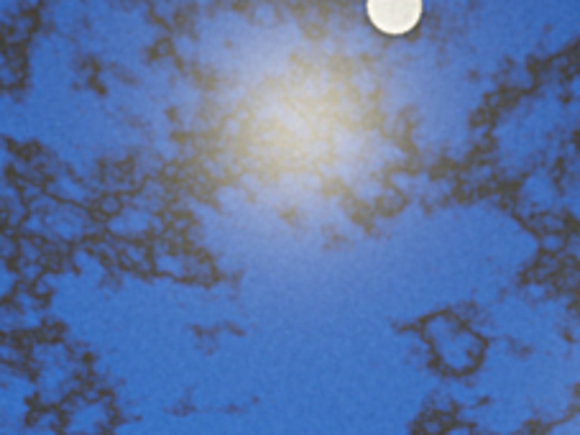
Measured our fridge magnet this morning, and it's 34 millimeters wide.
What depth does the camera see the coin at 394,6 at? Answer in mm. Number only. 345
